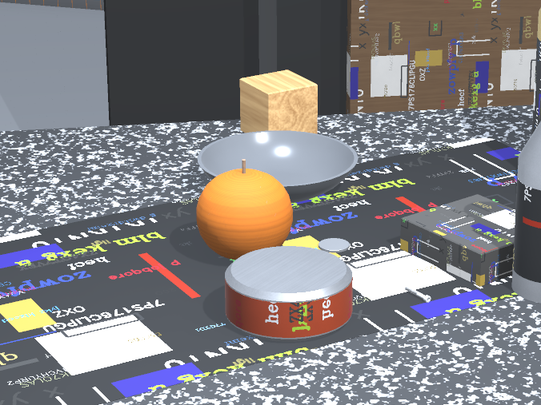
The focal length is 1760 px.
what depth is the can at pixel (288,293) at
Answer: approx. 113.4 cm
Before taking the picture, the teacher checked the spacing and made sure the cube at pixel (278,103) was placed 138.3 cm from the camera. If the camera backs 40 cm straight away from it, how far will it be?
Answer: 178.3 cm
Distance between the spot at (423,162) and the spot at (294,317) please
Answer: approx. 33 cm
